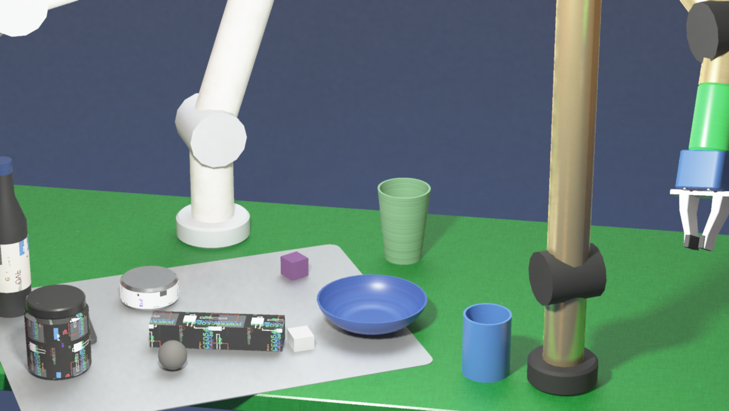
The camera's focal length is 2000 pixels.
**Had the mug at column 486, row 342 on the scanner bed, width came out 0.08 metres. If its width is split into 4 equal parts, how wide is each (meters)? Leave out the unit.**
0.02

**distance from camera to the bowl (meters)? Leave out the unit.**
3.6

